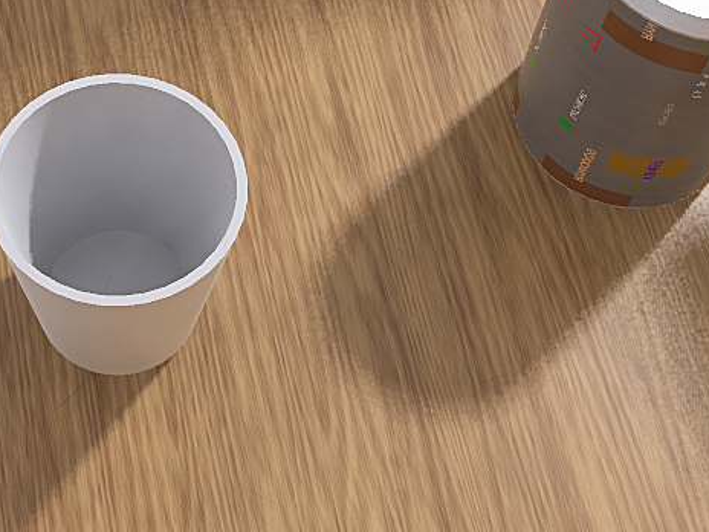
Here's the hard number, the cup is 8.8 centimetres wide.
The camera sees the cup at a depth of 67 centimetres.
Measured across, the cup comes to 8.8 centimetres.
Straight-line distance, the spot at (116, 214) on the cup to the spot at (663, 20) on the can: 21.7 centimetres.
